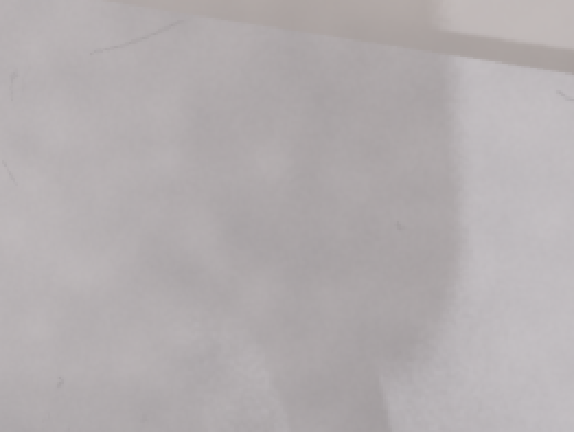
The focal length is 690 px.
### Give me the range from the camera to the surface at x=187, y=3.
Roughly 12.5 centimeters

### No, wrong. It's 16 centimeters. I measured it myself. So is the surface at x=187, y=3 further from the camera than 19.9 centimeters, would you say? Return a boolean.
False

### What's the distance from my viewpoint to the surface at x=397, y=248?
Roughly 14.5 centimeters

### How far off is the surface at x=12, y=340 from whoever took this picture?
Roughly 15.4 centimeters

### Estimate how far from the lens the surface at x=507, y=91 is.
Roughly 14.6 centimeters

